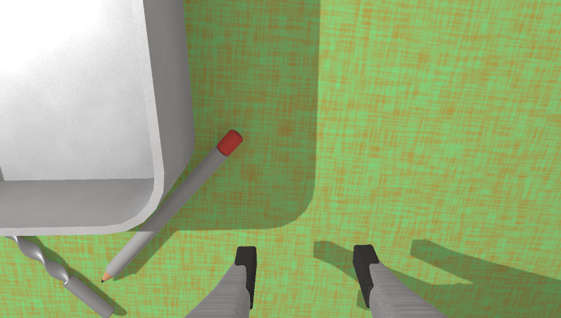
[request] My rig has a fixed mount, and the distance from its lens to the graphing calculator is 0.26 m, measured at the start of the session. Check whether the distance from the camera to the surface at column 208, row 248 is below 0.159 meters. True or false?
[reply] false
